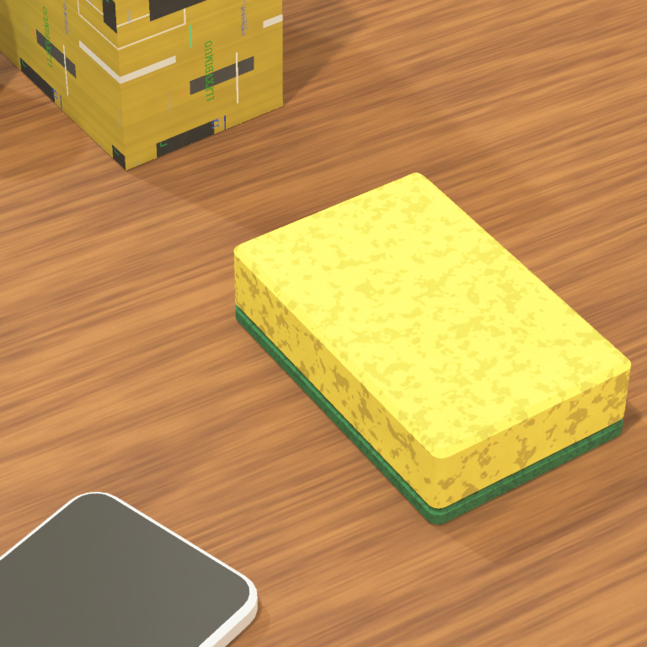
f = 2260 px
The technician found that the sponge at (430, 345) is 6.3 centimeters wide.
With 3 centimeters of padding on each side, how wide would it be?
12.3 centimeters
